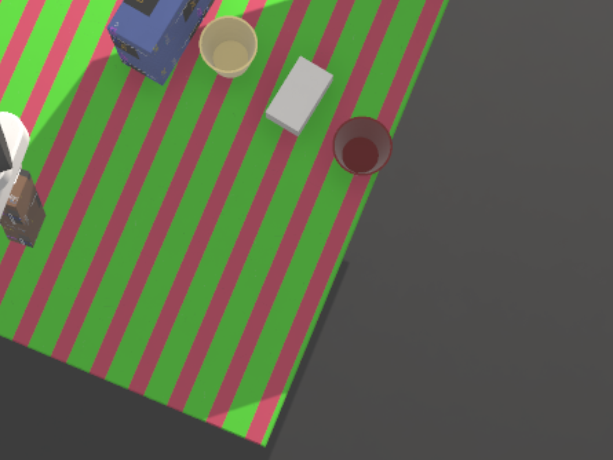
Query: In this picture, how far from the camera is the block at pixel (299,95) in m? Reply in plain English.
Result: The camera depth at the block at pixel (299,95) is 2.57 metres.
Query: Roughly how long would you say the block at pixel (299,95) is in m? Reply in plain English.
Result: The true length of the block at pixel (299,95), not its pixel size, is 0.1 metres.
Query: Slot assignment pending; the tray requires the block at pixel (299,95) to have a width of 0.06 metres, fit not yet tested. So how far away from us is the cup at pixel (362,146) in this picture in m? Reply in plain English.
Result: Relative to the camera, the cup at pixel (362,146) sits at a depth of 2.59 metres.
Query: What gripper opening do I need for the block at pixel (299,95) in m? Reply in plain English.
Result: The block at pixel (299,95) has a width of 0.05 metres.
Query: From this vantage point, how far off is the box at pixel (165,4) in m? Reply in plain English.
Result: Seen from the camera, the box at pixel (165,4) lies at a depth of 2.4 metres.
